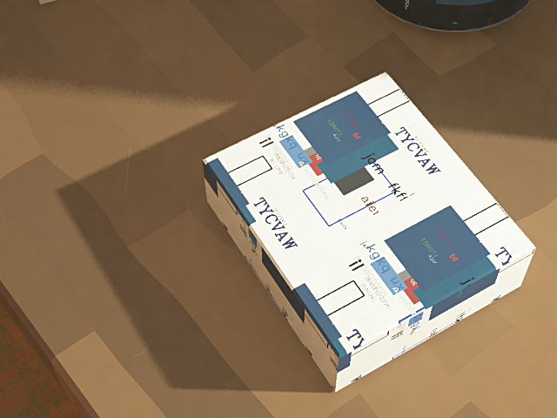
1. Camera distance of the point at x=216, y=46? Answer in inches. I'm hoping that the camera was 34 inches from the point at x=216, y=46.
15.8 inches
